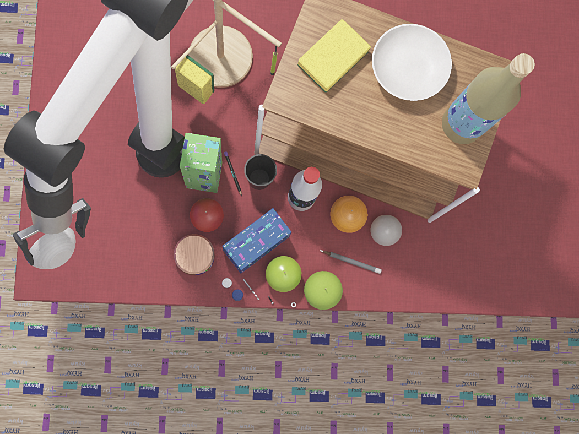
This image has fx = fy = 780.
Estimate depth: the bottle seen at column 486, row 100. ~1205 mm
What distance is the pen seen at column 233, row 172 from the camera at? ~1700 mm
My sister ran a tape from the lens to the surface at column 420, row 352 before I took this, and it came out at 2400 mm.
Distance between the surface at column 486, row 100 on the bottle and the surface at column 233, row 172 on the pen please ~650 mm
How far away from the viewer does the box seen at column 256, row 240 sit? ~1595 mm
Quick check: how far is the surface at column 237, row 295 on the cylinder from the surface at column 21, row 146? ~612 mm
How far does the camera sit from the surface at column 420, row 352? 2400 mm
